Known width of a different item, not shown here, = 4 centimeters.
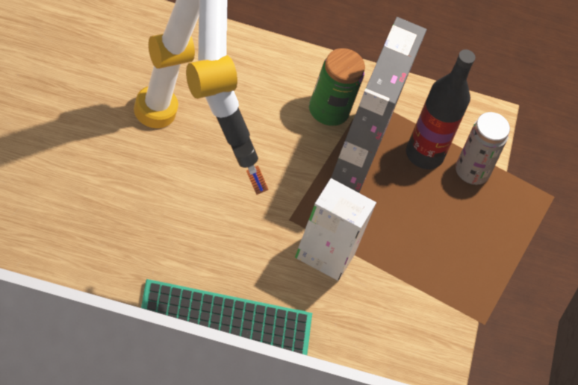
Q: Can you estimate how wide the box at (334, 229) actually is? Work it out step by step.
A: Depth ≈ 422.2 cm
Edge pixels: (310, 217), (359, 242)
Size in the image = √((359 − 310)² + (242 − 217)²) = 55 px
Focal length ≈ 2400 px
Real size = depth × size in the image ÷ focal length = 422.2 × 55 ÷ 2400 = 9.7 cm
